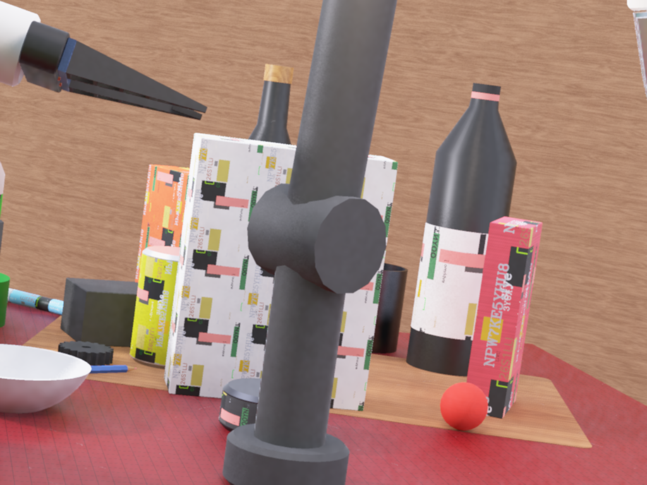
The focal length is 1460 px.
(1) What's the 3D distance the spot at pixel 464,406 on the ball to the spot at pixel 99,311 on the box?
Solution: 394 mm.
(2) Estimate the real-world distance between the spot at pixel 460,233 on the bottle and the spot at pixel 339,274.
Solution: 550 mm.
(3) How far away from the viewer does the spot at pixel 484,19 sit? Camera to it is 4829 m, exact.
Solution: 4829 m can't be right. It looks like about 4829 mm.
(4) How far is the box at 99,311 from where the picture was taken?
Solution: 1460 mm.
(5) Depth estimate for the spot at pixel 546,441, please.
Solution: 1315 mm.
